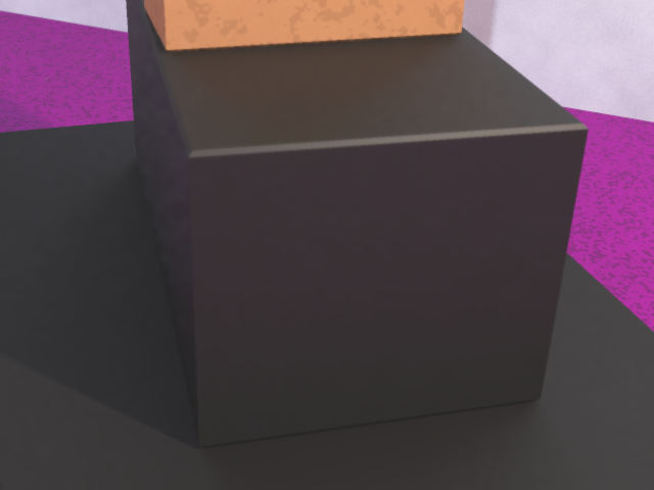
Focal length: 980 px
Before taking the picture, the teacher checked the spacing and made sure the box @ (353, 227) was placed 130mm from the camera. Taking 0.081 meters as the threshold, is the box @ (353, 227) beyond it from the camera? Yes.
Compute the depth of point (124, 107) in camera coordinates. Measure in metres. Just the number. 0.309
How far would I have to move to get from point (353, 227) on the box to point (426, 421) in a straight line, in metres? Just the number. 0.037
